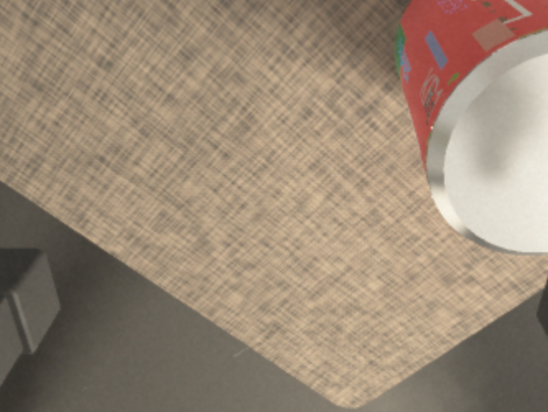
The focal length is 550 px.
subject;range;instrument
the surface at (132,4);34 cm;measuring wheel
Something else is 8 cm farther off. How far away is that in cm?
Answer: 42
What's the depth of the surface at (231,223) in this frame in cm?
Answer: 41.2
